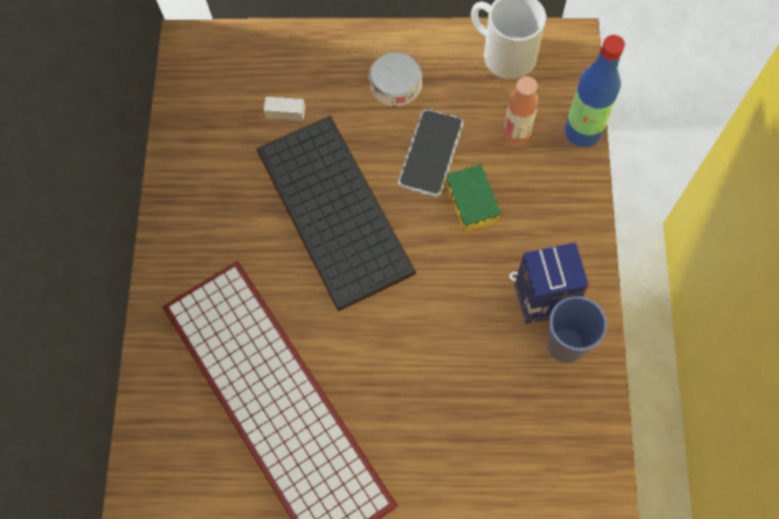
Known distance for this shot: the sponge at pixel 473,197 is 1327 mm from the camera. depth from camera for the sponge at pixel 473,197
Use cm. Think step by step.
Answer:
Depth ≈ 132.7 cm (as stated)
Answer: 132.7 cm
